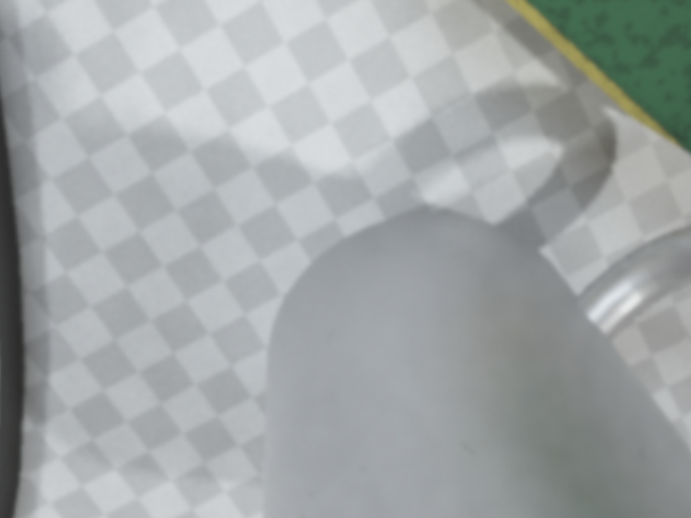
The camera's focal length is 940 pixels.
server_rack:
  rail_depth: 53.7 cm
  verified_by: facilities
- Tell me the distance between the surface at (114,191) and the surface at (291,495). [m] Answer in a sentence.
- In the real scene, the surface at (114,191) and the surface at (291,495) are separated by 0.081 meters, point to point.
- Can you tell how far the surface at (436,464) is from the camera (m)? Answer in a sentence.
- Along the camera's viewing axis, the surface at (436,464) is 0.11 meters out.
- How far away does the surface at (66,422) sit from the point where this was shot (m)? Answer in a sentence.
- Seen from the camera, the surface at (66,422) lies at a depth of 0.201 meters.
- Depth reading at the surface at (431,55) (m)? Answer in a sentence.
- Relative to the camera, the surface at (431,55) sits at a depth of 0.178 meters.
